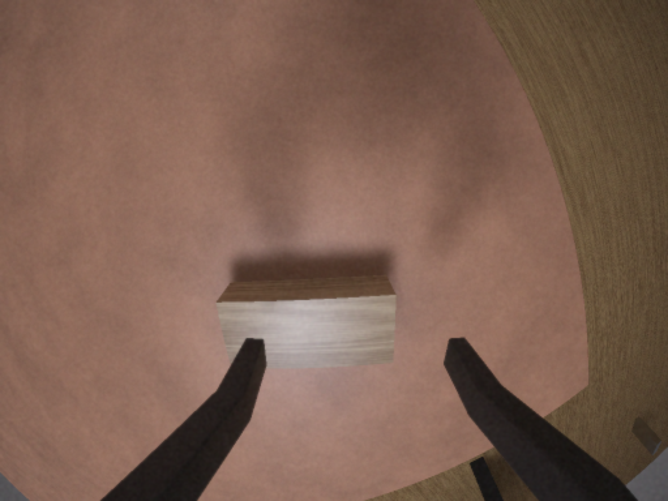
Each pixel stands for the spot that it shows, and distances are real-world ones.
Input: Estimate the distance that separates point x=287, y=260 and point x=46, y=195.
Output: ~0.163 meters
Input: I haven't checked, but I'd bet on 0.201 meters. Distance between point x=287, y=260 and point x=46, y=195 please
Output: ~0.163 meters
